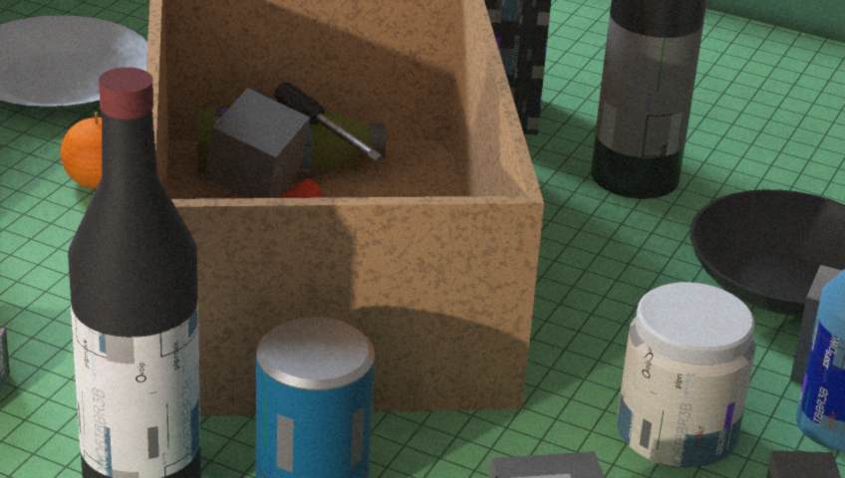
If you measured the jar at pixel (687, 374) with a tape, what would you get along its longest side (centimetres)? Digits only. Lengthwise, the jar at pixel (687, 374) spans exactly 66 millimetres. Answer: 6.6
